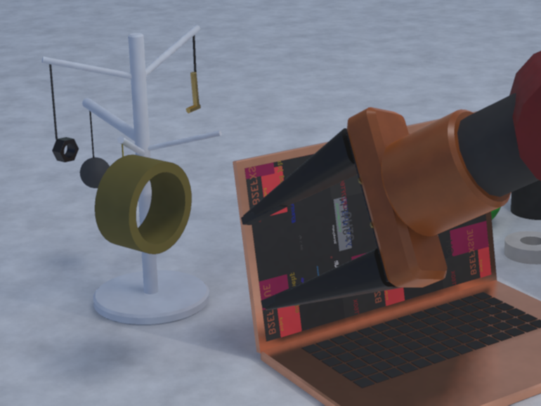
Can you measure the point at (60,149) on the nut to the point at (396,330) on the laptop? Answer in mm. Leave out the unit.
431
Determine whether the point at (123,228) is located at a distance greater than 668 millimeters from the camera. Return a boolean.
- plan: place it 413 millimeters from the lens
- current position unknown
True.
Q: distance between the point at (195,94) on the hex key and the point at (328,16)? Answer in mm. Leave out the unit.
1848
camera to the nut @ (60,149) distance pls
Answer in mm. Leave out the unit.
1342
